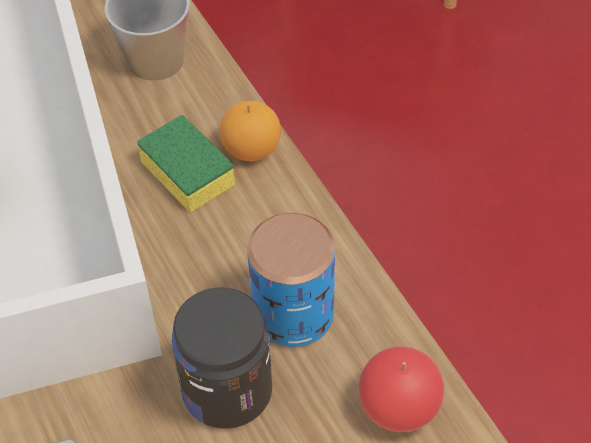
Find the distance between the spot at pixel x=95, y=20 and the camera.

Somewhere near 129.9 centimeters.

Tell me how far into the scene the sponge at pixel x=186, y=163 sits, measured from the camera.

The depth is 113 centimeters.

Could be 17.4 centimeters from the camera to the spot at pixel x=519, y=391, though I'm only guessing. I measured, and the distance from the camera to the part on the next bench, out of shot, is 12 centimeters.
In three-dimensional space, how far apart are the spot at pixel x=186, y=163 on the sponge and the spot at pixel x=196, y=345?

The distance is about 26.6 centimeters.

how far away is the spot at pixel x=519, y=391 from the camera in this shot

The spot at pixel x=519, y=391 sits about 194.5 centimeters away.

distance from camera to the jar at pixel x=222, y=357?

Around 90.9 centimeters.

